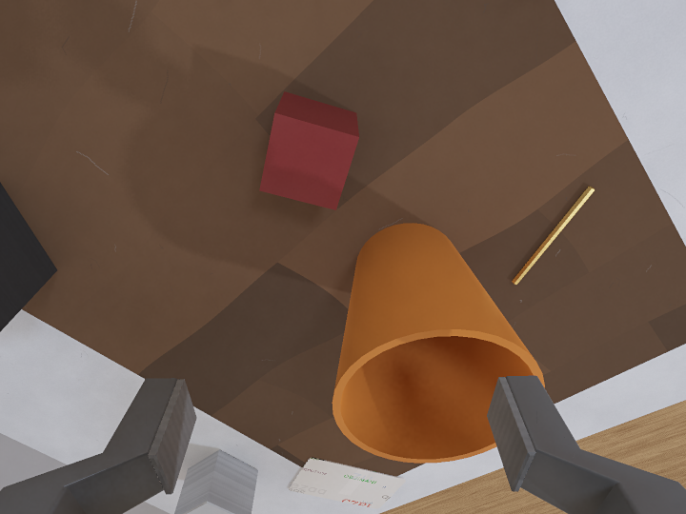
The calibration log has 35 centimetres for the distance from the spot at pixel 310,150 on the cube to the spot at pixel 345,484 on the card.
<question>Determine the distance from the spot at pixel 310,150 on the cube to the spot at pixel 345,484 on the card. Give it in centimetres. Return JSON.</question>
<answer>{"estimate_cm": 35}</answer>
